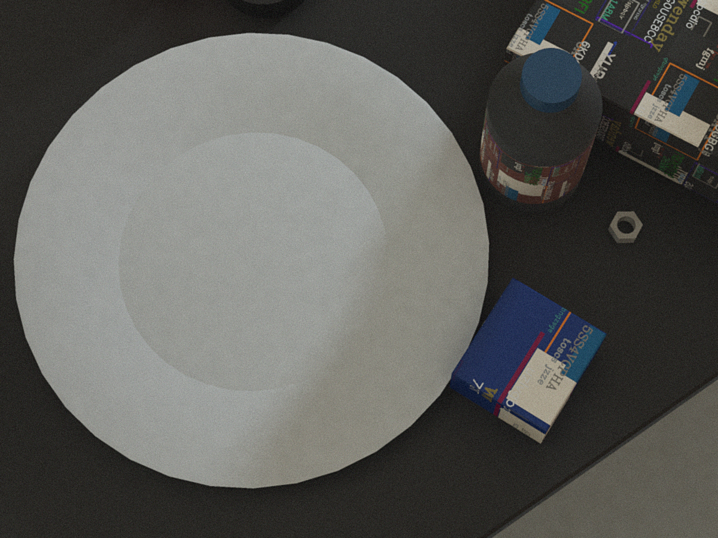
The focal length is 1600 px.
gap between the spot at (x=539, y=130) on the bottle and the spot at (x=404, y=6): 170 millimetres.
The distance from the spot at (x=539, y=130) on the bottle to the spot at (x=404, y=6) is 170 millimetres.
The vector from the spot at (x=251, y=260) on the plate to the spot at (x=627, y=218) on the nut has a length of 213 millimetres.
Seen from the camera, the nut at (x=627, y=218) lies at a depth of 898 millimetres.
